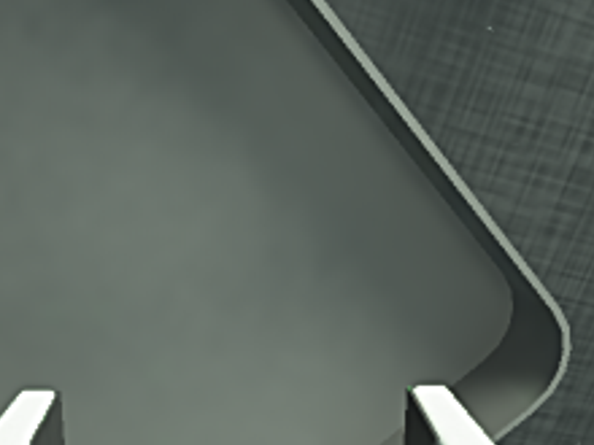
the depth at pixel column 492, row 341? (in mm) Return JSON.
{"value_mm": 327}
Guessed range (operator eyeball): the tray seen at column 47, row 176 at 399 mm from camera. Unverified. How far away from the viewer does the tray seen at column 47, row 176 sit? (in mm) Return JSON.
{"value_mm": 257}
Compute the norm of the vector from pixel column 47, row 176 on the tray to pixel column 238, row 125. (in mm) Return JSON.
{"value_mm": 76}
